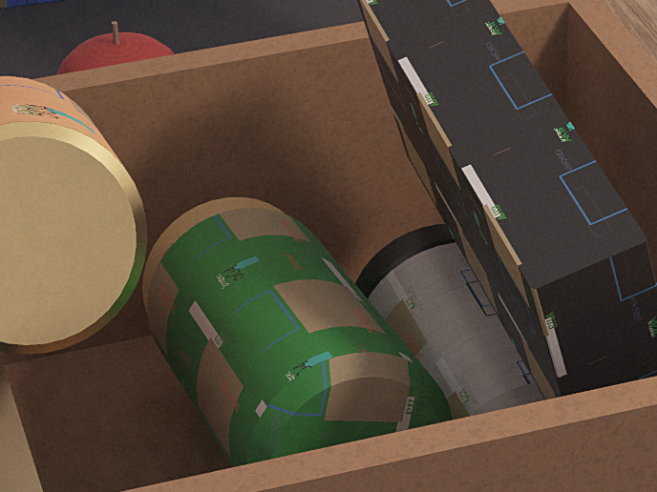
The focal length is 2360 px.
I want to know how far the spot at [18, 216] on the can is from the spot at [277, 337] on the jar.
About 10.1 cm
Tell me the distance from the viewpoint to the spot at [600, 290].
About 71.4 cm
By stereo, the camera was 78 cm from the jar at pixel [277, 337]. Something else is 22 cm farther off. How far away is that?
100 cm
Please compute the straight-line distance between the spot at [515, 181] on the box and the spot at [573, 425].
About 8.5 cm
